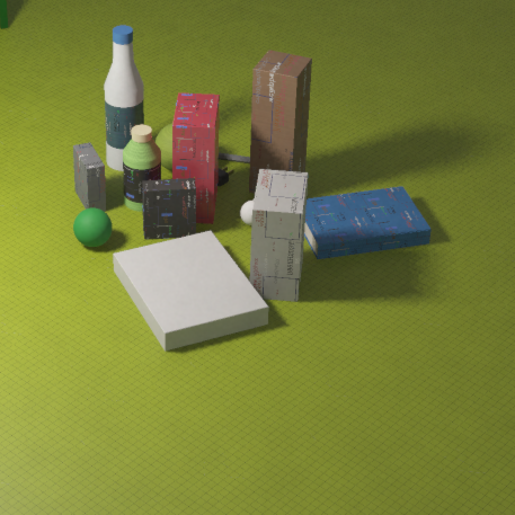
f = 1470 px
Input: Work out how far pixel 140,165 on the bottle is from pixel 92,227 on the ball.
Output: That's roughly 0.13 m.
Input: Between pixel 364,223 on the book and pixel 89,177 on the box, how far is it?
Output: About 0.41 m, straight-line.
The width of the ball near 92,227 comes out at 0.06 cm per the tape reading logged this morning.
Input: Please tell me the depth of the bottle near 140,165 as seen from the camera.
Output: The camera is 2.17 m from the bottle near 140,165.
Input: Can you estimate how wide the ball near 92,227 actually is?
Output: I think there's been a mix-up: it looks like 0.06 m, not 0.06 cm.
